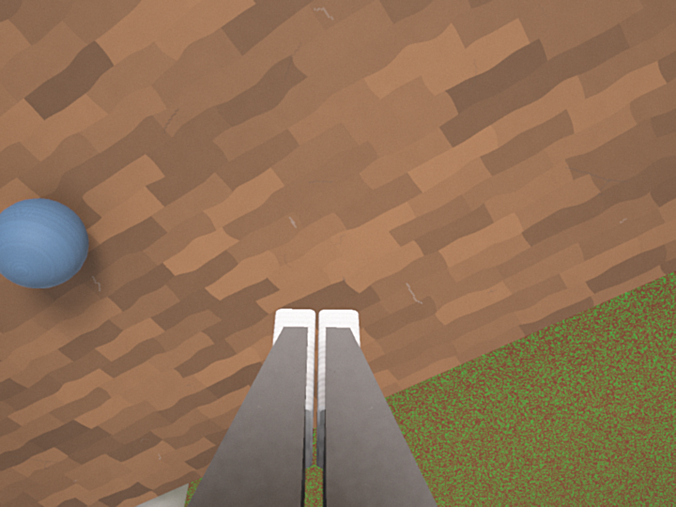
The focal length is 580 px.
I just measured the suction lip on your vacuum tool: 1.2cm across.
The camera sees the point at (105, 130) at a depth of 24.9cm.
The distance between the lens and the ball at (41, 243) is 24.1cm.
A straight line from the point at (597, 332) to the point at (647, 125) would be 116cm long.
